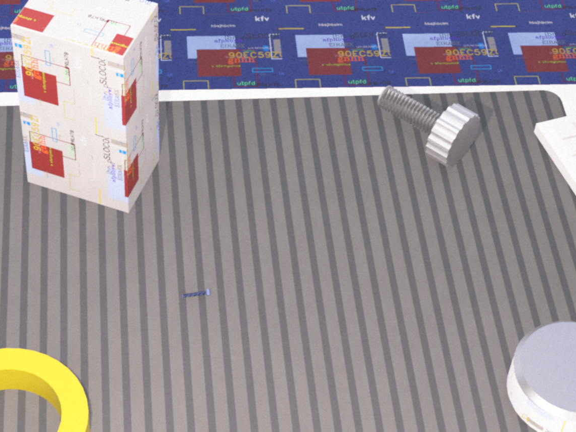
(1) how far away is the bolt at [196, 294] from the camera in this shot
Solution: Close to 1.067 metres.
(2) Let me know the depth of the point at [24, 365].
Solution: 0.991 metres, roughly.
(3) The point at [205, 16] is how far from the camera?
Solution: Approximately 2.397 metres.
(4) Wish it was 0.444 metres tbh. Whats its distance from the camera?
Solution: 2.397 metres.
